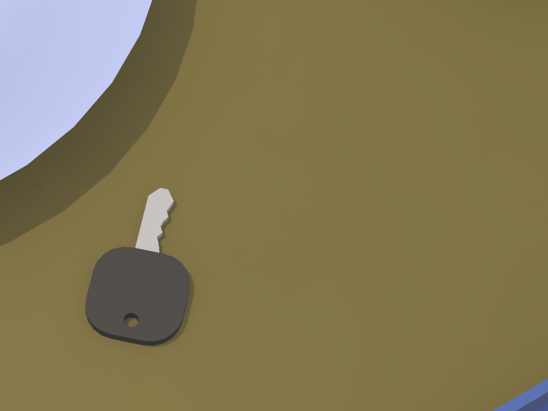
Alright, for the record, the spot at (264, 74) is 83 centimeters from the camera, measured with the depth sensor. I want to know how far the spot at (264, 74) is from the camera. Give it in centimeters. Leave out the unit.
83

